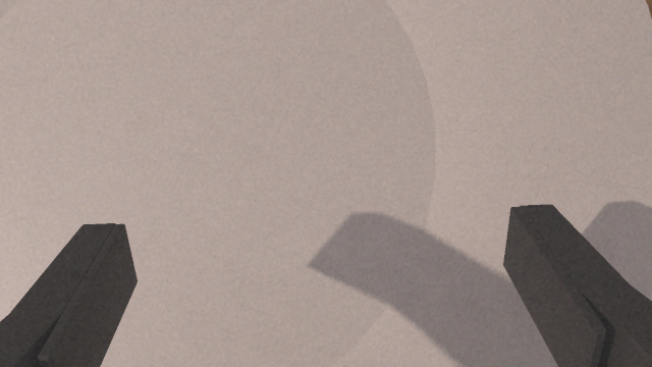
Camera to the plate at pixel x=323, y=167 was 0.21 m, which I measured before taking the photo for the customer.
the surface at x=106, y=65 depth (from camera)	0.23 m
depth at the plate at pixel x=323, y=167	0.21 m
